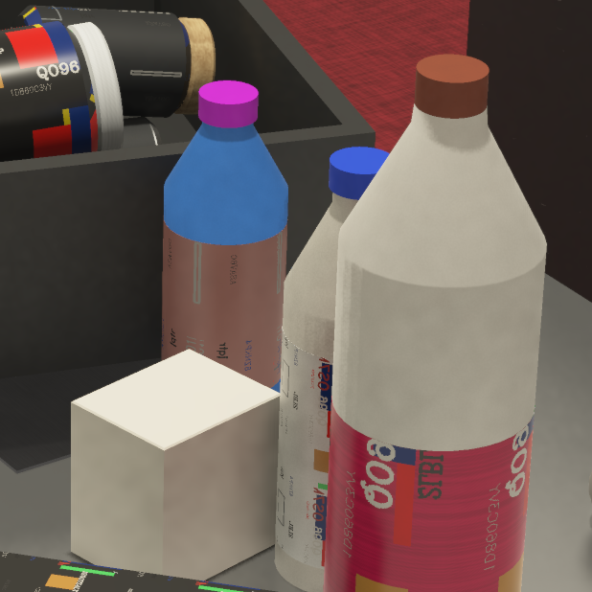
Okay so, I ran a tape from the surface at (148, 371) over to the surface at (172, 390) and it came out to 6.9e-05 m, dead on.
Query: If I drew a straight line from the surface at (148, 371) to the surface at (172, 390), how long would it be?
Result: That 6.9e-05 m doesn't fit this picture. I'd estimate 0.02 m.
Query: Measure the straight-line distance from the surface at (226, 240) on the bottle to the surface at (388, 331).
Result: 0.31 m.
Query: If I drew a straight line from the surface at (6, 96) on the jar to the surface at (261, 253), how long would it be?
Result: 0.2 m.
